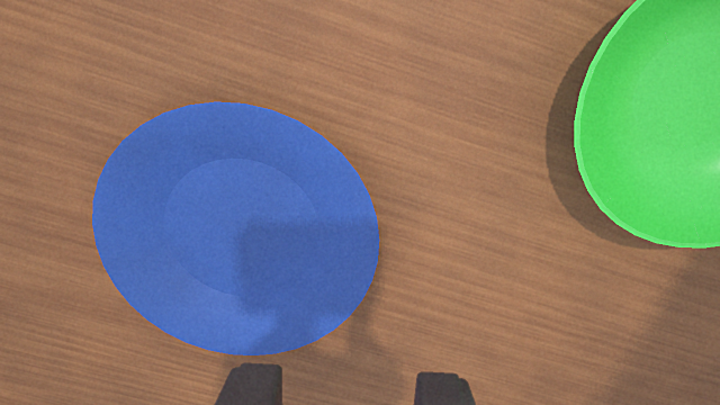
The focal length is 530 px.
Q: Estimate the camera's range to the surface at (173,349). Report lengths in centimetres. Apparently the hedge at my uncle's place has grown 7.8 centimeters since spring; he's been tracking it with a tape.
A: 39.8 centimeters
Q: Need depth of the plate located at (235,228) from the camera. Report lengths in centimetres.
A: 35.1 centimeters
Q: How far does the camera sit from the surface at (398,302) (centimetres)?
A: 37.8 centimeters
